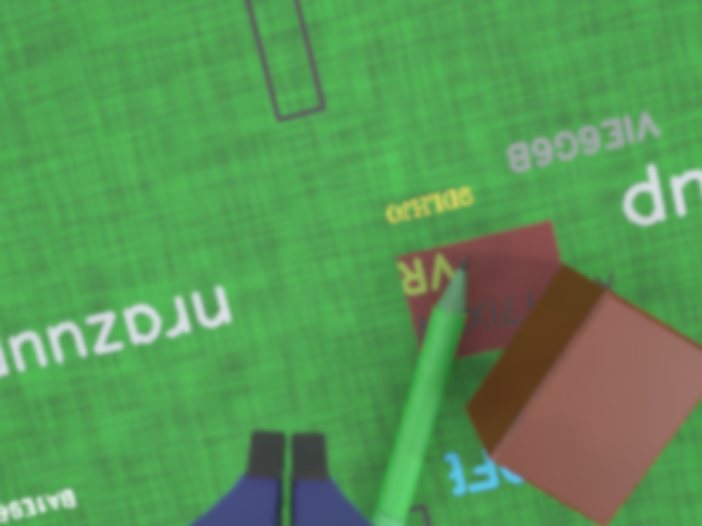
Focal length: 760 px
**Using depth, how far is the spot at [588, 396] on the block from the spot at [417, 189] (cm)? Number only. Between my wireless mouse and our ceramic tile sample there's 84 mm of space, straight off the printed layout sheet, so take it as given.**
7.7

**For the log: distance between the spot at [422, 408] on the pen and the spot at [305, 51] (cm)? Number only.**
11.7

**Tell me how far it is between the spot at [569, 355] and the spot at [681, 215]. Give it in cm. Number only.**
6.7

